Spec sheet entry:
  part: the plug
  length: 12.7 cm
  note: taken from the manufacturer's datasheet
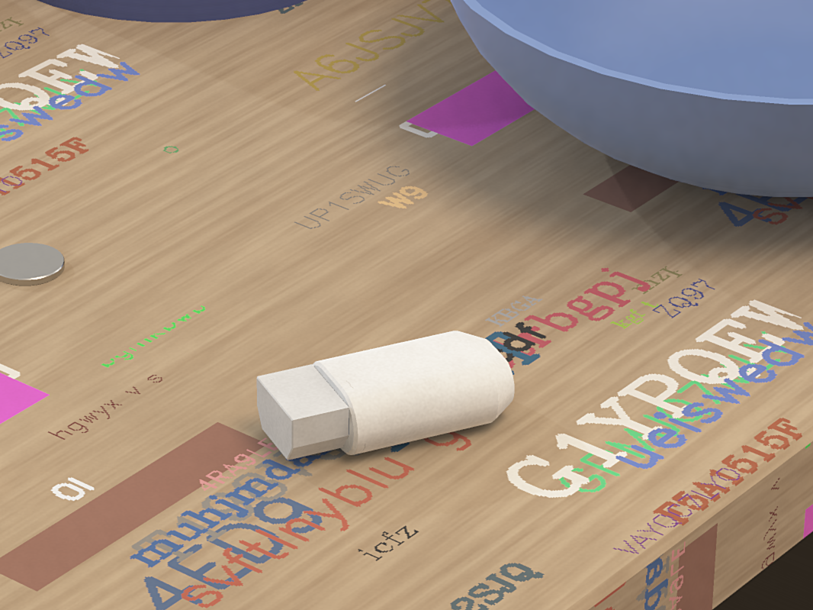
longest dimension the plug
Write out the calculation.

Real span = 12.7 cm (your figure)
So the length is 12.7 cm.
